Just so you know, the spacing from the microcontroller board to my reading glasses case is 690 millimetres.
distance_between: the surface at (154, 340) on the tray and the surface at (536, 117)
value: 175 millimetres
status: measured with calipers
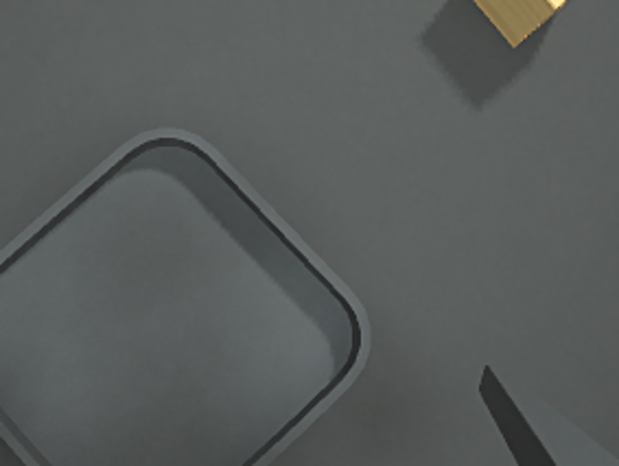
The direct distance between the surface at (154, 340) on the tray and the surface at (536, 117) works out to 175 millimetres.
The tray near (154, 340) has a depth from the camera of 196 millimetres.
